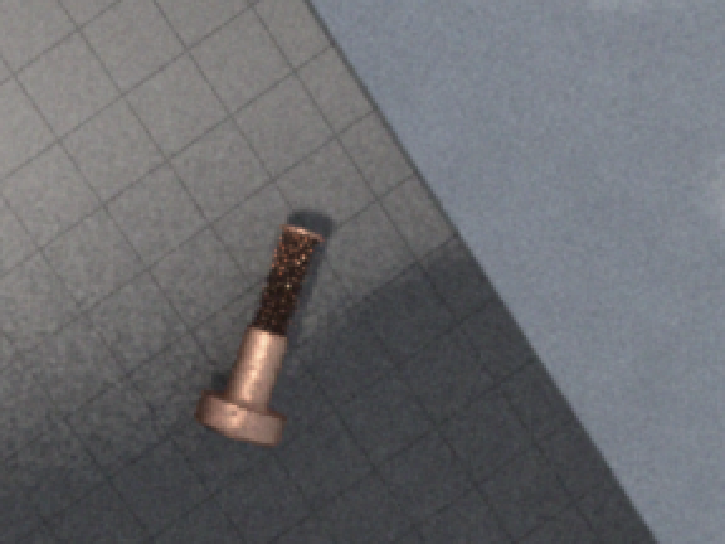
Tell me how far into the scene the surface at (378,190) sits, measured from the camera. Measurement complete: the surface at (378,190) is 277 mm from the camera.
277 mm.
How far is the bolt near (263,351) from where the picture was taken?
258 mm.
